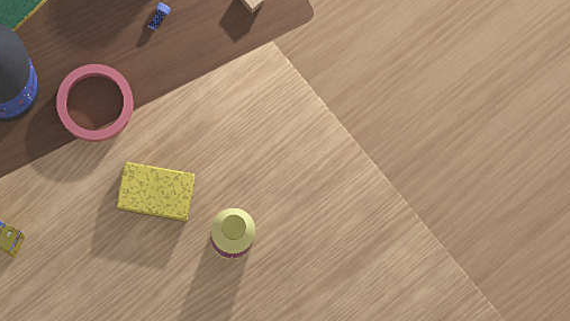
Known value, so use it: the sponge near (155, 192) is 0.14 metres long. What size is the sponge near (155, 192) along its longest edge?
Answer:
The stated value is 0.14 metres.
